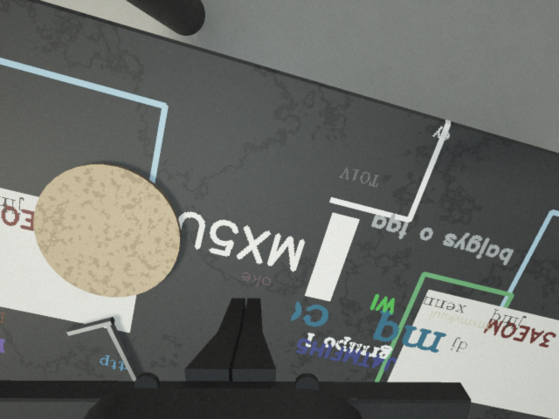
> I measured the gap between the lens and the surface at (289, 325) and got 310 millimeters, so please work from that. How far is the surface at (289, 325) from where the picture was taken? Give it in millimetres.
310 mm
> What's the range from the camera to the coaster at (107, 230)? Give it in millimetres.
approximately 273 mm
